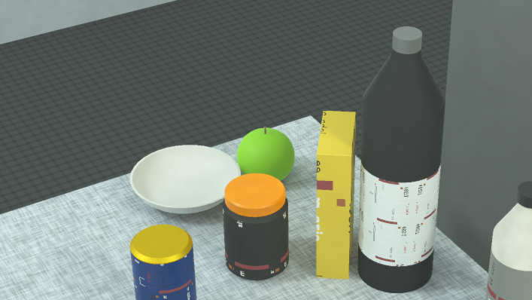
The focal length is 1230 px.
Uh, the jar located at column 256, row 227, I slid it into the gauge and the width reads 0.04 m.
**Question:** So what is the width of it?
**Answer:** 0.04 m

